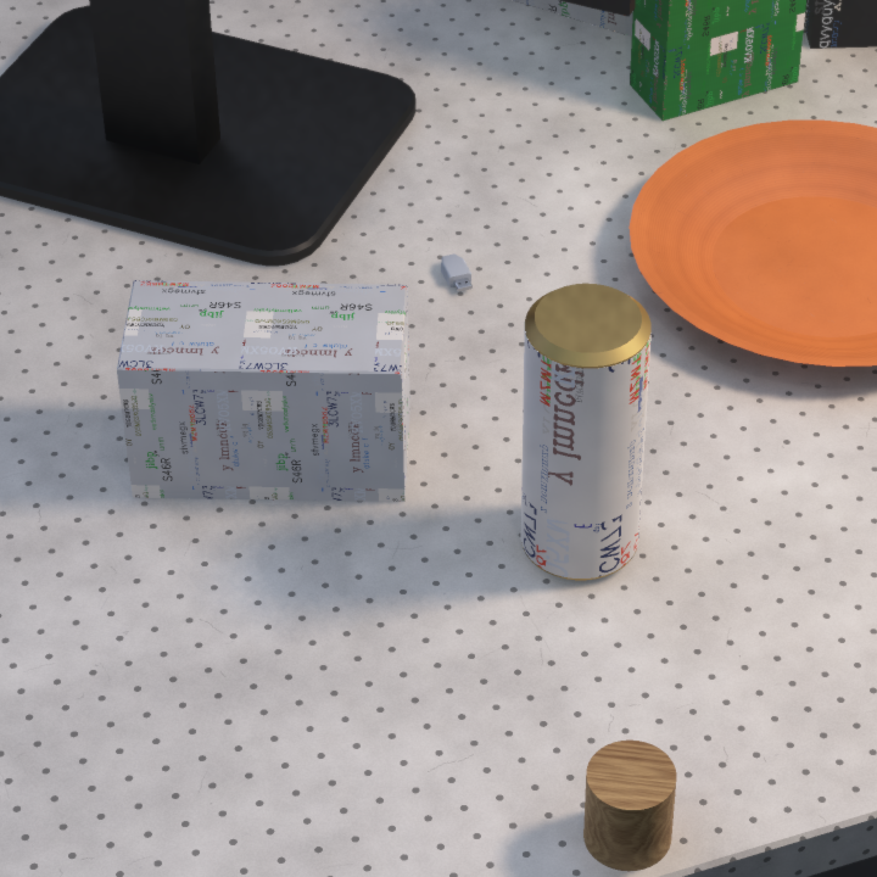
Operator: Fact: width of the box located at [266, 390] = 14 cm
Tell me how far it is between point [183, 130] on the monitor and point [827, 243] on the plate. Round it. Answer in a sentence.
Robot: Measured in 3D, the distance from point [183, 130] on the monitor to point [827, 243] on the plate is 37 cm.
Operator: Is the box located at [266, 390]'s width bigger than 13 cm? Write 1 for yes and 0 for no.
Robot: 1
